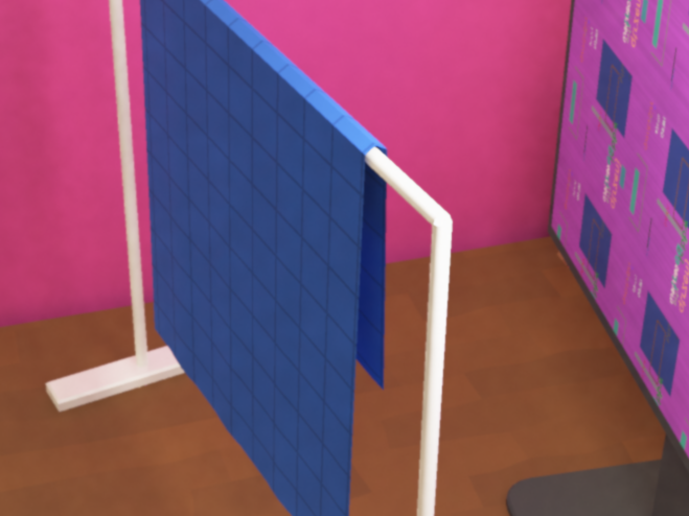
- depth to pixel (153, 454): 1.291m
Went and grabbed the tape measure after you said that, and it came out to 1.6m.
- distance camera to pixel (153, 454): 1.6m
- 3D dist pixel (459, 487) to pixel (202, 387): 0.274m
